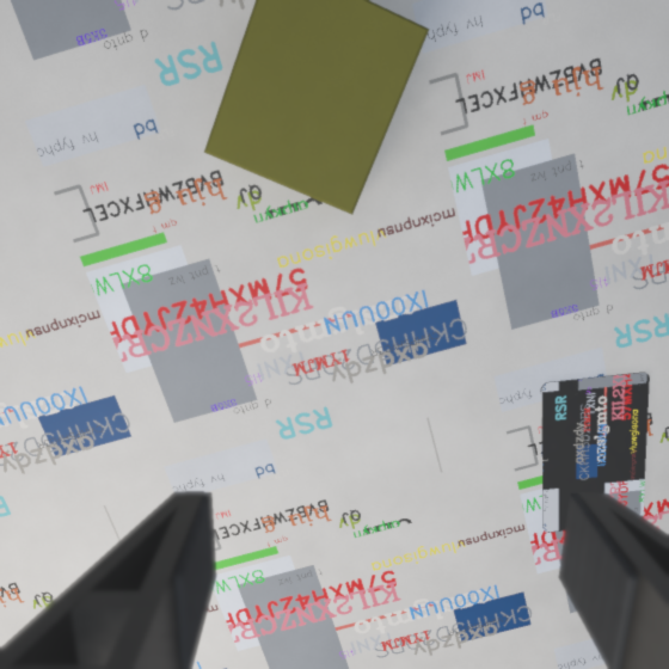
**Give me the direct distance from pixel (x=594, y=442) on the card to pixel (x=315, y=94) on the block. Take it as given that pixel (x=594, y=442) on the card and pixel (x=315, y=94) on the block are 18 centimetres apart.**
18 centimetres

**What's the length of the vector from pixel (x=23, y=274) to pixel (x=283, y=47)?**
approximately 12.9 centimetres

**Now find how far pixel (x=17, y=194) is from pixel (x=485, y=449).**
approximately 20.9 centimetres

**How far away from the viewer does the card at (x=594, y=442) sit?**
approximately 25.4 centimetres

